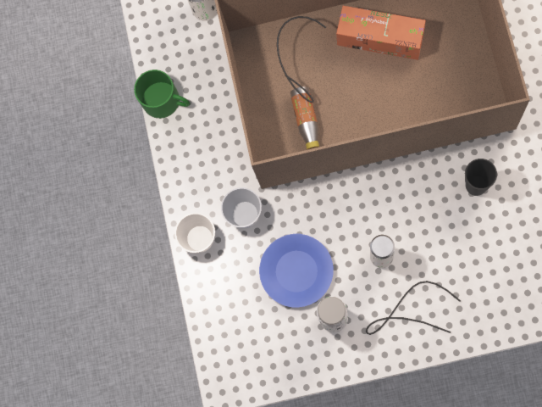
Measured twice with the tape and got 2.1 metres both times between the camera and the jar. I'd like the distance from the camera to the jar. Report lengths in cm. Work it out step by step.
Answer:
Distance = 210.0 cm (as stated)
There's nothing to calculate: the depth is 210.0 cm.
